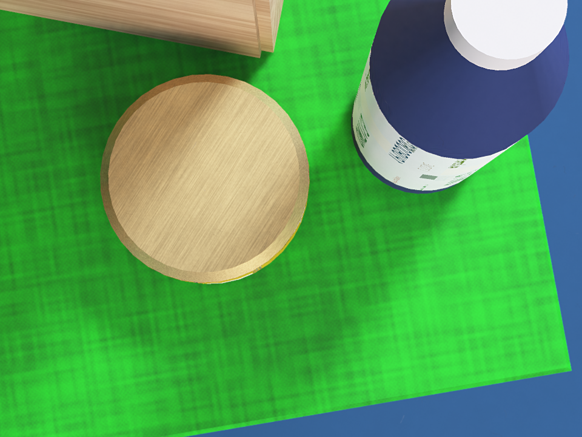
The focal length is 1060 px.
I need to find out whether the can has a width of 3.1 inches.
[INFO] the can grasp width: 3.3 inches
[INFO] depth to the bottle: 12 inches
